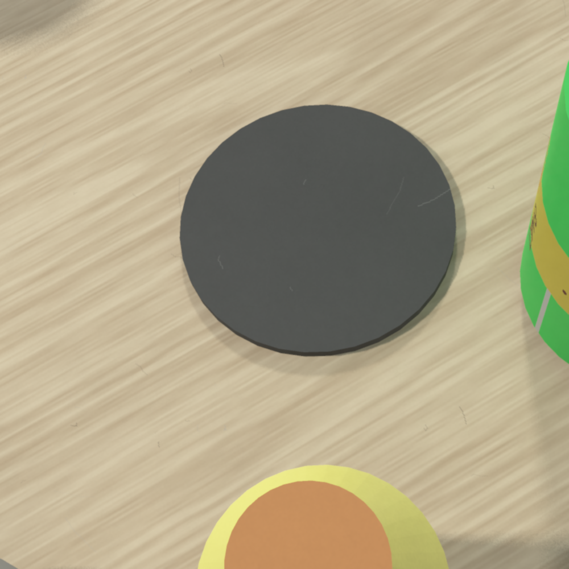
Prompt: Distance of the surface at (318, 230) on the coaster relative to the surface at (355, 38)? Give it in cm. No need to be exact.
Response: It comes to 8 centimetres.

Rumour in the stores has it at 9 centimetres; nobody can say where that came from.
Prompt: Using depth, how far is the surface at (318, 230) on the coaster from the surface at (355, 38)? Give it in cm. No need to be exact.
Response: About 8 centimetres, straight-line.

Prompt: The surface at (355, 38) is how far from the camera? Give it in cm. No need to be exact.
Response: It's about 38 centimetres away.

